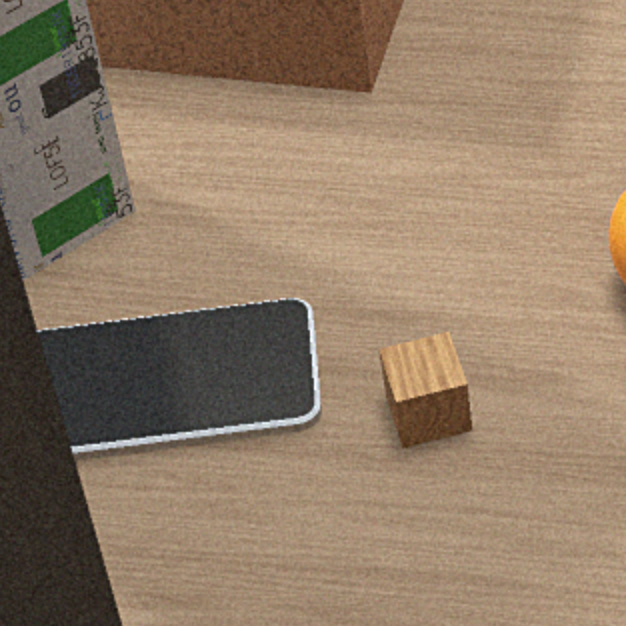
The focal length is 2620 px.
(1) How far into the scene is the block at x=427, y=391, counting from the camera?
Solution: It's 1.071 meters away.
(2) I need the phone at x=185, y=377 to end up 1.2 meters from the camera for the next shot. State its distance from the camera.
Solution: Approximately 1.111 meters.
